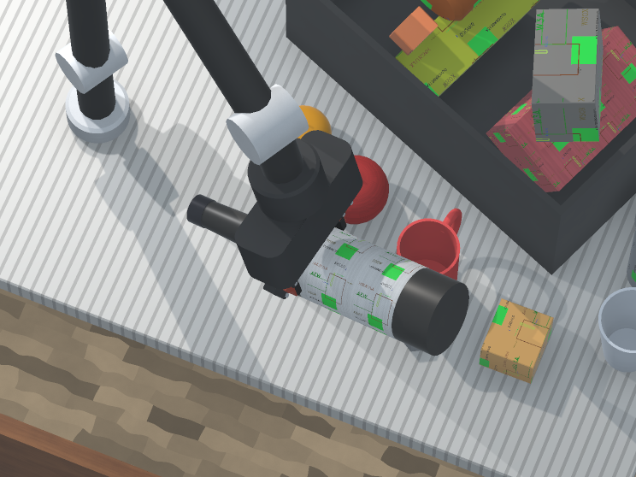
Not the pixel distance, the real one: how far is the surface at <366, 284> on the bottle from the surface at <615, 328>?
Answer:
0.48 m.
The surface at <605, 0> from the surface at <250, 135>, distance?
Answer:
0.82 m.
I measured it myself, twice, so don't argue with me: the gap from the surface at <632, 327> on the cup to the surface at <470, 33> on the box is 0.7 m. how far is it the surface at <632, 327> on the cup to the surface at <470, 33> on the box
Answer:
0.7 m.
